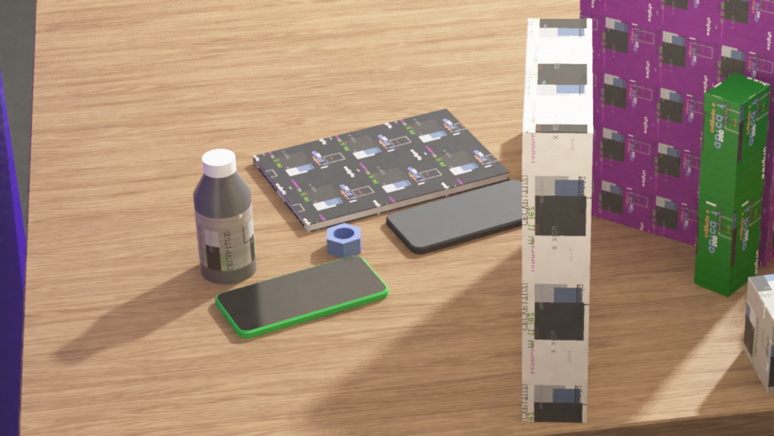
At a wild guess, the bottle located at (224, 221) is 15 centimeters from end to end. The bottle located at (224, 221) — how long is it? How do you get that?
Depth ≈ 189.6 cm
Opposite edges: (217, 149), (230, 283)
Apparent span = √((230 − 217)² + (283 − 149)²) = 135 px
Focal length ≈ 2050 px
Actual span = depth × apparent span / focal length = 189.6 × 135 / 2050 = 12.5 cm
